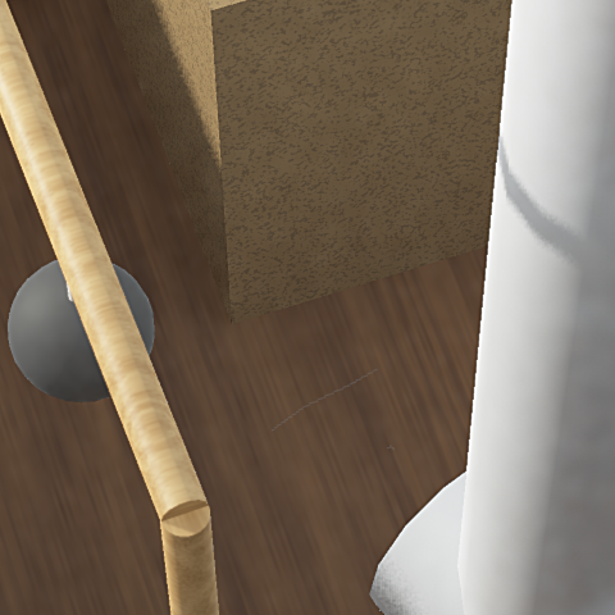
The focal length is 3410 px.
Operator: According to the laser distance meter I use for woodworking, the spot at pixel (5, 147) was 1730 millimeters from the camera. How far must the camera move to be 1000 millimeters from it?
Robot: 730 millimeters
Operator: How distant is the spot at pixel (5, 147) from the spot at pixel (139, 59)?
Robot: Roughly 82 millimeters
